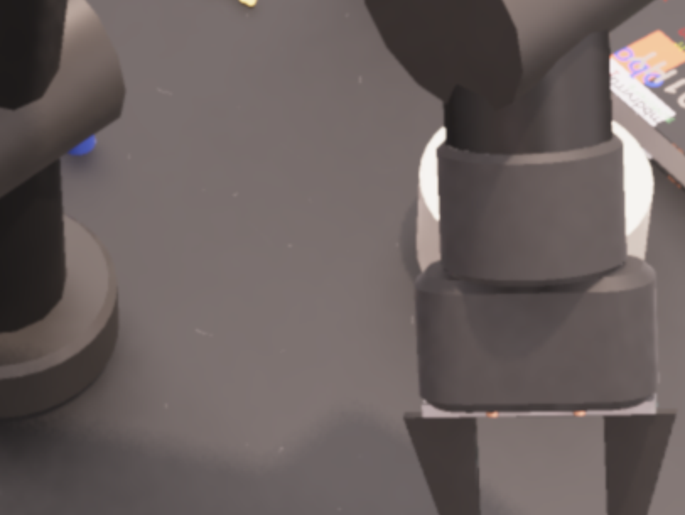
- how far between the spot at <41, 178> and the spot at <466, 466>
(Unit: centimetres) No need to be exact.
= 26
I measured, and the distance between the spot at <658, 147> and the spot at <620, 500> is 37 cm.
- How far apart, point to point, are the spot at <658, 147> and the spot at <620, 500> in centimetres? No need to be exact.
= 37
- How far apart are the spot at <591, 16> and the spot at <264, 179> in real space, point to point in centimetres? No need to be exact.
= 42
